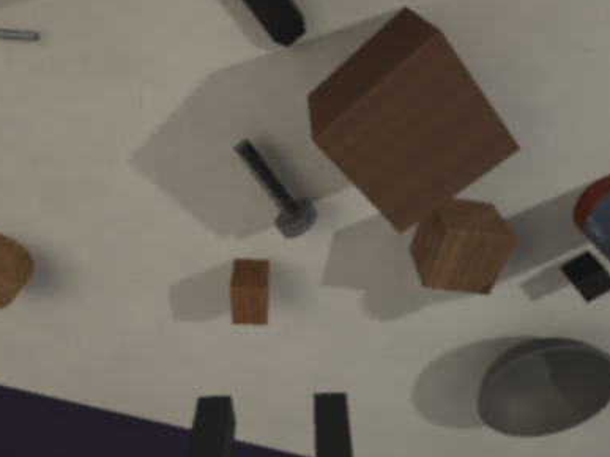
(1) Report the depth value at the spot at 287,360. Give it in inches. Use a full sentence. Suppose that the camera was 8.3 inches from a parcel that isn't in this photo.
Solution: The camera sees the spot at 287,360 at a depth of 13.5 inches.
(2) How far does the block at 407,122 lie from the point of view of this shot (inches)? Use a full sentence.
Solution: The block at 407,122 sits 7.4 inches from the camera.
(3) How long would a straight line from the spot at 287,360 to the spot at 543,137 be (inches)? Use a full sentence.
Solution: A straight line from the spot at 287,360 to the spot at 543,137 would be 8.7 inches long.
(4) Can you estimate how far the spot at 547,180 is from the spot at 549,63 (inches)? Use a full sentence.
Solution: In the real scene, the spot at 549,63 and the spot at 547,180 are separated by 2.6 inches, point to point.
